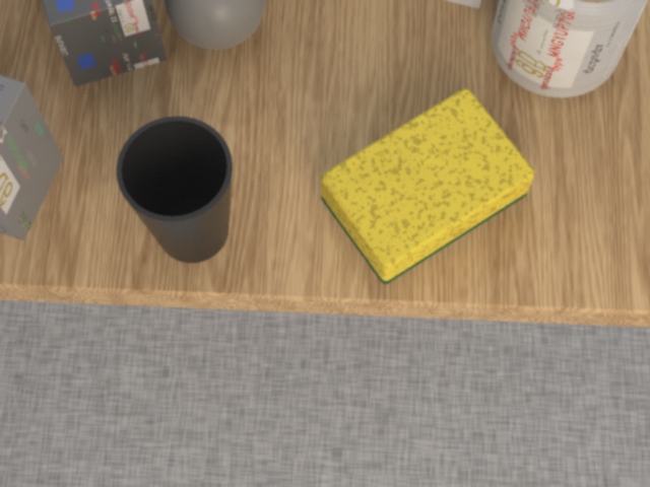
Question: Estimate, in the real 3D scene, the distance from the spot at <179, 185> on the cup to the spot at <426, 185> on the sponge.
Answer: 15.5 centimeters

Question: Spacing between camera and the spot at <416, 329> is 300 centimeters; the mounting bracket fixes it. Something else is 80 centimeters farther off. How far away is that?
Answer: 380 centimeters

